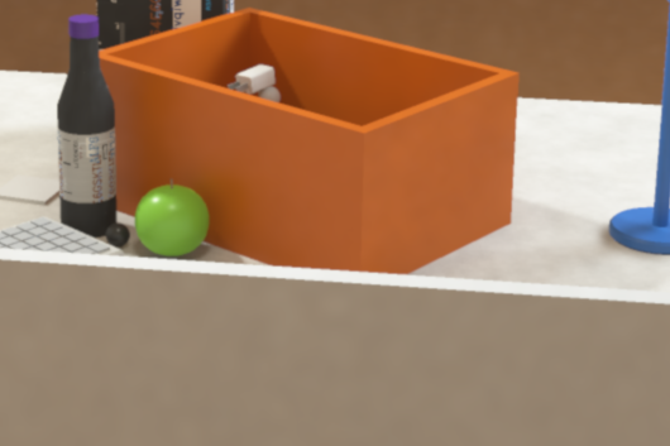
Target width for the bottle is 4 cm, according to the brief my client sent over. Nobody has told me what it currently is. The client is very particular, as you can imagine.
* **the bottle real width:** 6 cm
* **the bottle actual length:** 23 cm
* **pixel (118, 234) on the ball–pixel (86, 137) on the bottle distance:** 11 cm
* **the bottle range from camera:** 189 cm
